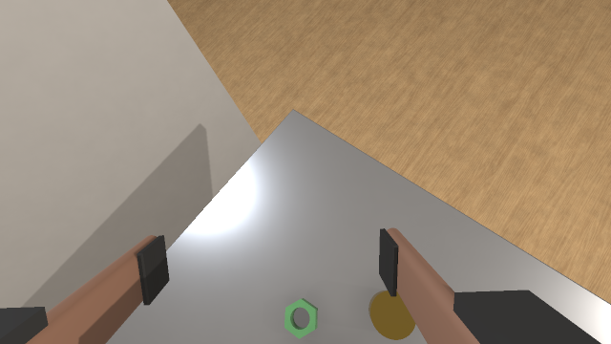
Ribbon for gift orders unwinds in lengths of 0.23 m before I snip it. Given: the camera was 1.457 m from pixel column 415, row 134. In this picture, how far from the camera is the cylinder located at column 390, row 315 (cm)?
37.8 cm
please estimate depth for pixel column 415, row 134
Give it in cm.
145.7 cm
